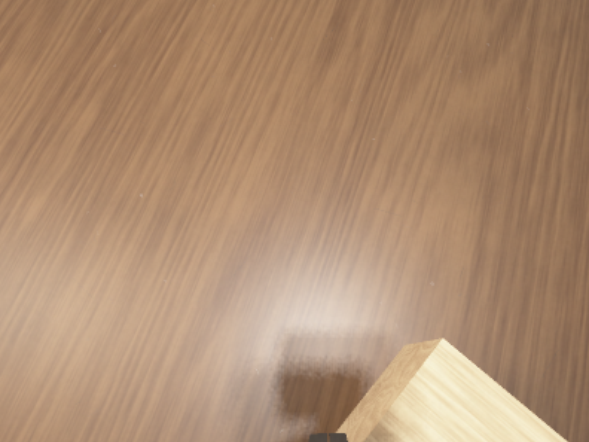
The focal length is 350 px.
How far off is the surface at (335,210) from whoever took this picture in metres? about 0.19 m
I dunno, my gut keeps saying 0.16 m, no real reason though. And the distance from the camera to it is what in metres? about 0.19 m
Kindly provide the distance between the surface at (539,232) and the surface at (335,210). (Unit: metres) about 0.11 m
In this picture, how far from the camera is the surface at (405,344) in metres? about 0.16 m
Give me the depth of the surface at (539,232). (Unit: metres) about 0.177 m
